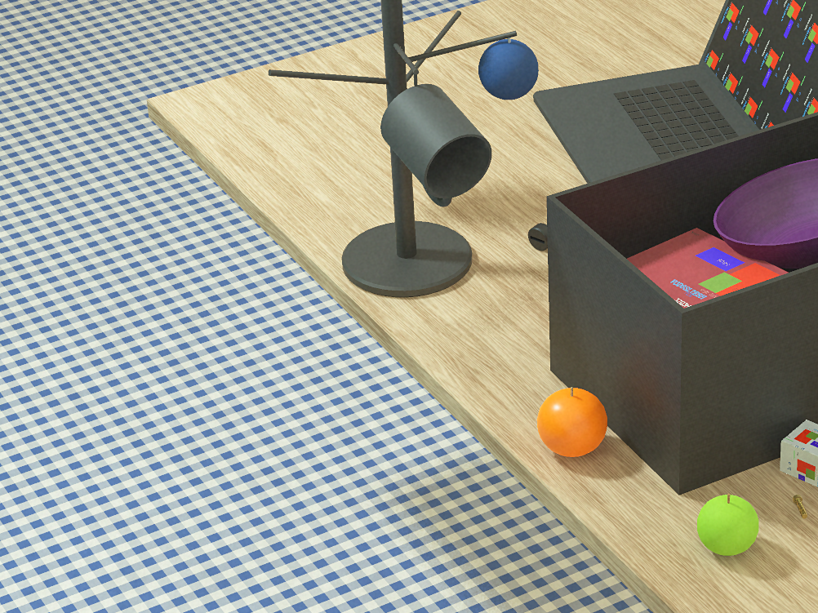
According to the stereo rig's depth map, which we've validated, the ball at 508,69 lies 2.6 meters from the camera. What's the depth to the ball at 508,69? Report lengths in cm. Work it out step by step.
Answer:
Depth = 260.0 cm (from the question)
Answer: 260.0 cm
